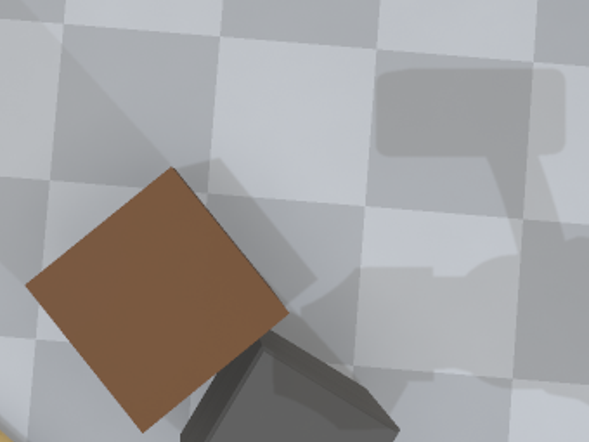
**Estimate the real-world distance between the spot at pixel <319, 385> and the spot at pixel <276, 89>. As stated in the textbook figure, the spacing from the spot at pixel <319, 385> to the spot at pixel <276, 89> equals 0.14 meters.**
0.14 meters

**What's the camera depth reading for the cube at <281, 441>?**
0.316 meters

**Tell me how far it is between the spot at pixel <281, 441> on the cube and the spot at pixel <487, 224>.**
0.148 meters

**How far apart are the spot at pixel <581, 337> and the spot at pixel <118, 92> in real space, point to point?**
0.249 meters

